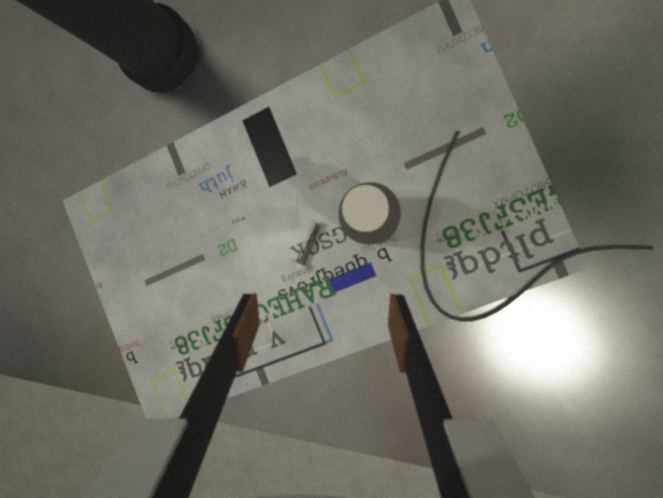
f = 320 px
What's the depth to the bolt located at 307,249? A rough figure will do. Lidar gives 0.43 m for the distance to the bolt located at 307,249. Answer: 0.43 m.
